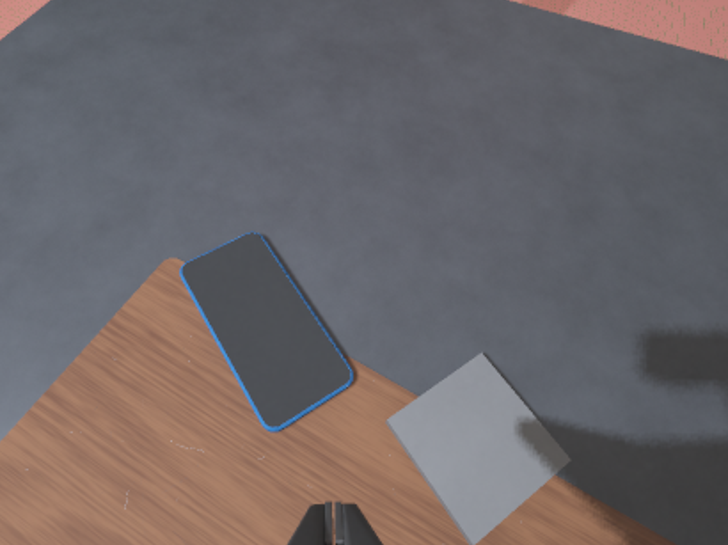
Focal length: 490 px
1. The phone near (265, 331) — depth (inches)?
I'd estimate 14.4 inches.
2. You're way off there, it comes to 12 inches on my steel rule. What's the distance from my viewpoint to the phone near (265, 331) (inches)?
No need to estimate: it's 12 inches.
